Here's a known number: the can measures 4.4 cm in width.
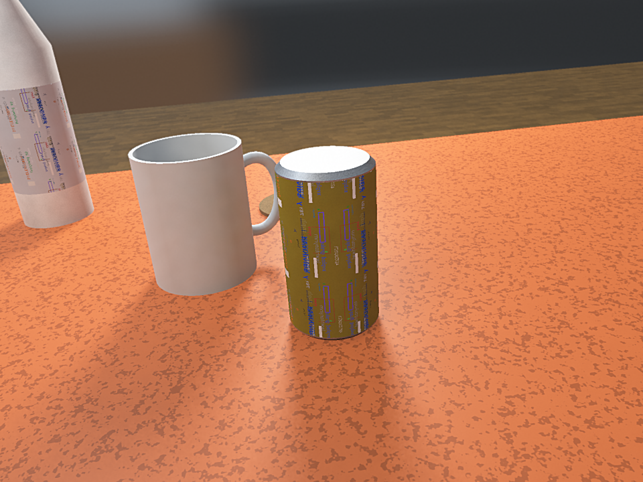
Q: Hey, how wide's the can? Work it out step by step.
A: Actual span ≈ 4.4 cm, as given
So the width is 4.4 cm.
